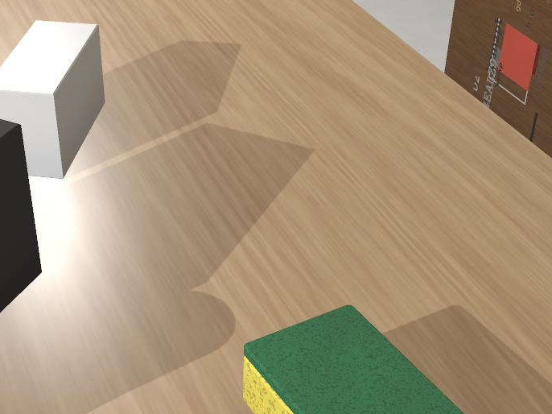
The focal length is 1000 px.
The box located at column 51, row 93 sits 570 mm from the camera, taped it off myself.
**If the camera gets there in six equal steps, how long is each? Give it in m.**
0.095 m

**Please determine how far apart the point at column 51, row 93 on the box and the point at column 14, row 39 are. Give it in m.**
0.211 m

